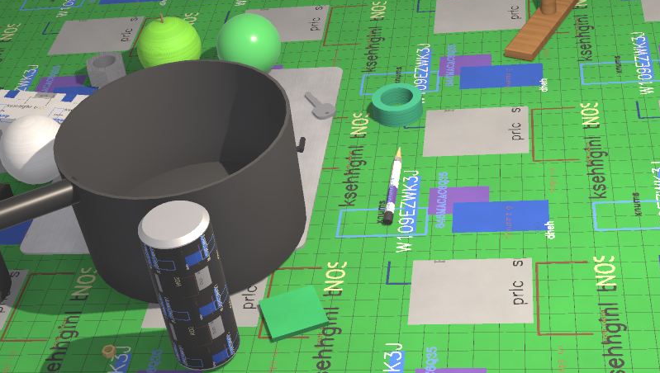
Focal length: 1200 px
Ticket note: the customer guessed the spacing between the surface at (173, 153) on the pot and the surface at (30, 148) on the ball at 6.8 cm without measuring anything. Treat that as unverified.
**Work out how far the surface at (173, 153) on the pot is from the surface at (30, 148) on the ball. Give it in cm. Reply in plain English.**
Close to 13.2 cm.

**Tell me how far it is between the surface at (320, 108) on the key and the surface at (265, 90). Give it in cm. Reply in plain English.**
The distance is about 14.4 cm.

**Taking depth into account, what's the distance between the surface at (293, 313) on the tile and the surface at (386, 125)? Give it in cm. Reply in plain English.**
That's roughly 26.6 cm.

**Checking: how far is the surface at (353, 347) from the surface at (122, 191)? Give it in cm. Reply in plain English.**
My estimate is 30.4 cm.

